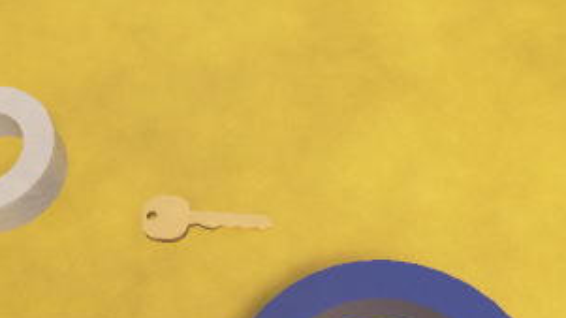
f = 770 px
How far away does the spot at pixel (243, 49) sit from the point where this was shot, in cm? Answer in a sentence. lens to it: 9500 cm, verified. About 32.9 cm, going by the photo. Is 9500 cm a typo?
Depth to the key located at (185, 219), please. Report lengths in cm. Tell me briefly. Close to 28.7 cm.
